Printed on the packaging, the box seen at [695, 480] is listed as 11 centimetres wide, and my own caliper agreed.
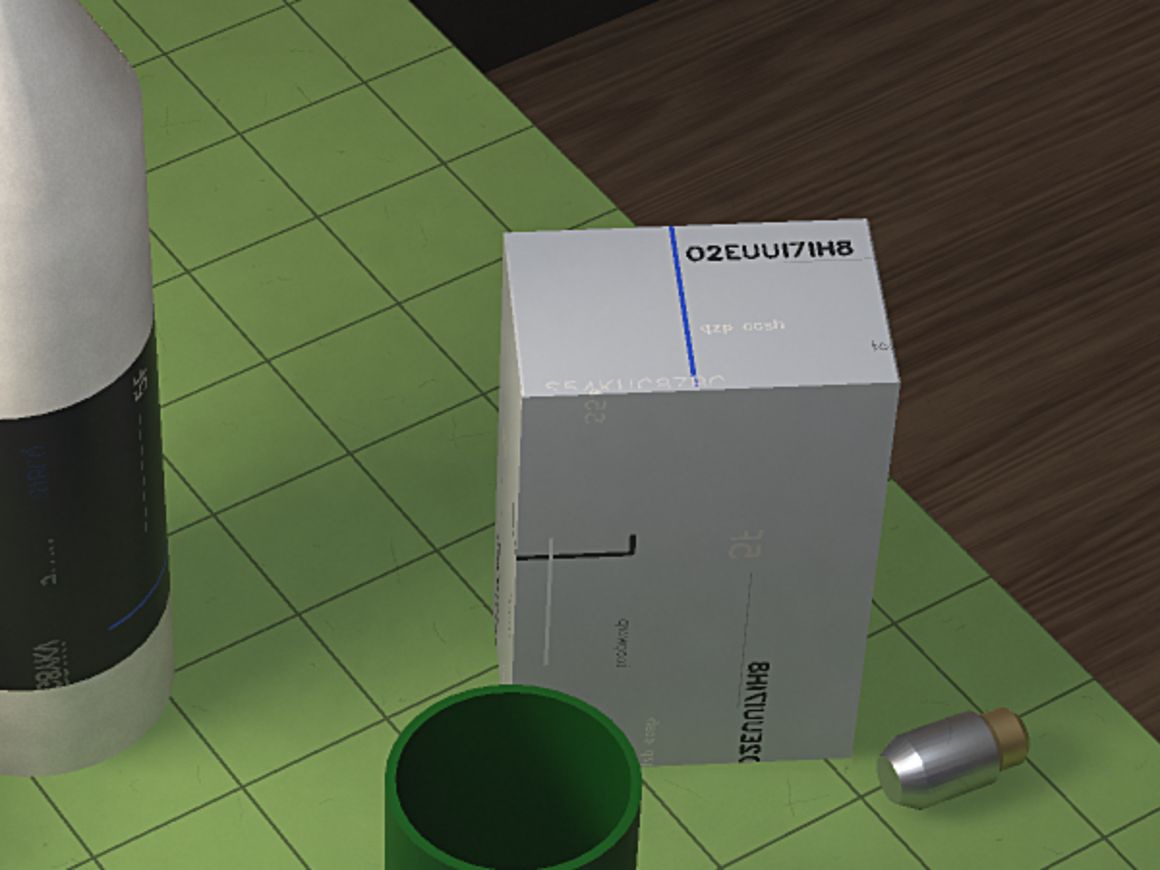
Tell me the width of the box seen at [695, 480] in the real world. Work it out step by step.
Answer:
Real size ≈ 11.0 cm (given)
There's nothing to calculate: the width is 11.0 cm.
